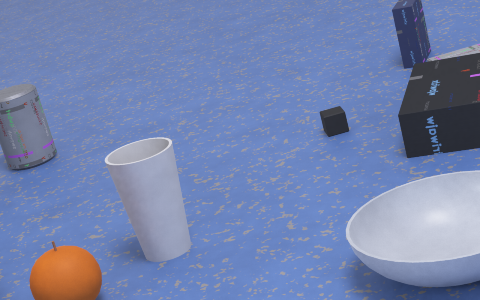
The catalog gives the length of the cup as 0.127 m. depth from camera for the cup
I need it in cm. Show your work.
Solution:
Physical size = 12.7 cm, as given
Edge pixels: (134, 142), (182, 254)
Size in pixels = sqrt((182 - 134)^2 + (254 - 142)^2) = 122 px
Focal length: about 1030 px
Distance = focal length * physical size / size in pixels = 1030 * 12.7 / 122 = 107.2 cm
